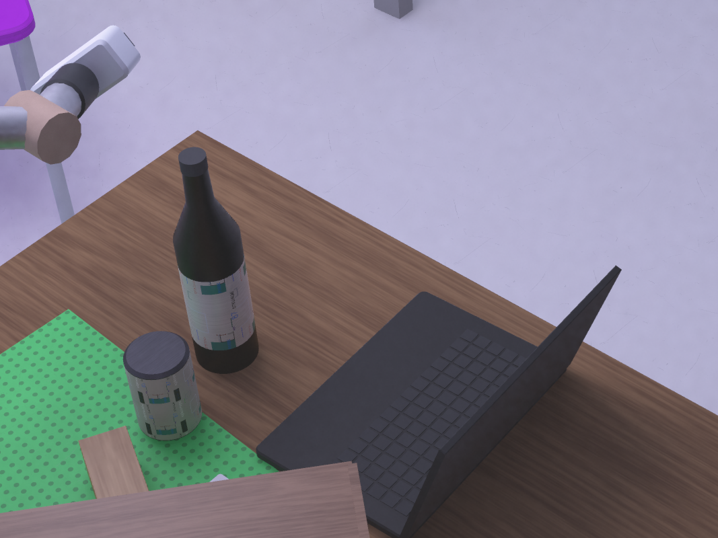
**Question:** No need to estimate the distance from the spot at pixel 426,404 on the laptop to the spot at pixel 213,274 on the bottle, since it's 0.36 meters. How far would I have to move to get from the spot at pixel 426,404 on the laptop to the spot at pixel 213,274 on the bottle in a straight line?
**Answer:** 0.36 meters

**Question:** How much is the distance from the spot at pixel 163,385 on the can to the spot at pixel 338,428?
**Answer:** 0.26 meters

